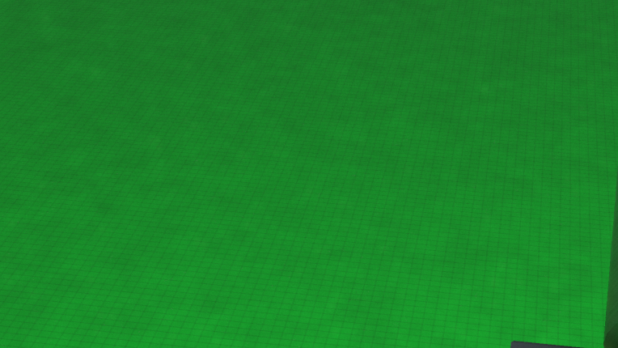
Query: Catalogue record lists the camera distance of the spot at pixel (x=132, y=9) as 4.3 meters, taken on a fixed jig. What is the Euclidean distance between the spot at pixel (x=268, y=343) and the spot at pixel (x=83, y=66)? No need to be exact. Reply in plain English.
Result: It comes to 1.5 meters.
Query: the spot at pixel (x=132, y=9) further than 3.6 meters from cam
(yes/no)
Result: Yes
